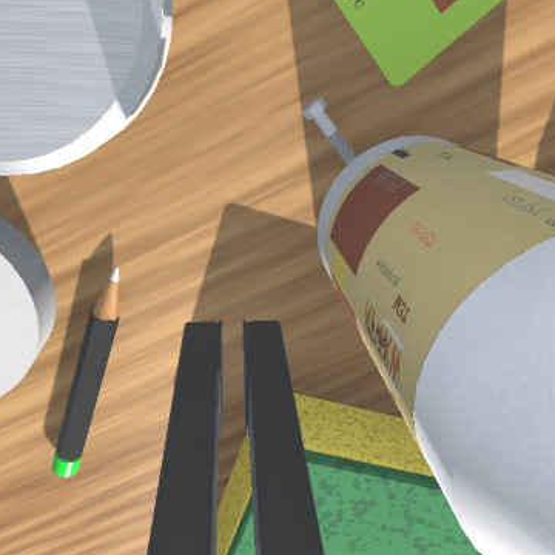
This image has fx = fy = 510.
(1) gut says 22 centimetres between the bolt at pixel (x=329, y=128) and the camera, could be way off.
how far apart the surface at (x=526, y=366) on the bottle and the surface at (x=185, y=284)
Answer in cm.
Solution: 12.9
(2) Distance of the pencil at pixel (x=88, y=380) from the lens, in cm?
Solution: 17.8
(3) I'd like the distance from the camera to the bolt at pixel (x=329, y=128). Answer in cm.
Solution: 15.9
